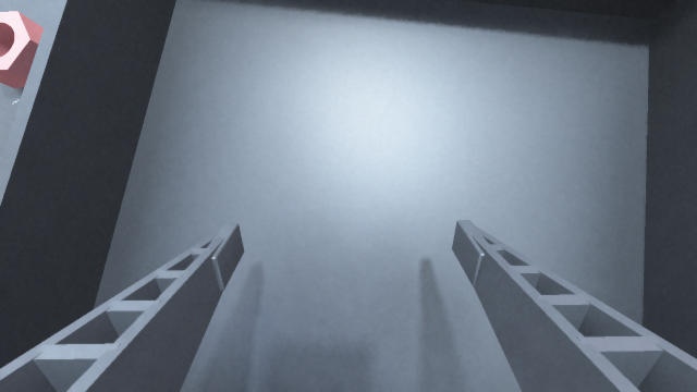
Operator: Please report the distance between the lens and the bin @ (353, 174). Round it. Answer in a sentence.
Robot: Measured from the camera, the bin @ (353, 174) is 17 cm away.
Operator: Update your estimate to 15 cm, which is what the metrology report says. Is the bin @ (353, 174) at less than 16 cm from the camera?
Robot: yes
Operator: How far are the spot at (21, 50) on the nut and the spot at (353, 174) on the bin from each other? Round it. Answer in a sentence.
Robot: The Euclidean distance from the spot at (21, 50) on the nut to the spot at (353, 174) on the bin measures 19 cm.
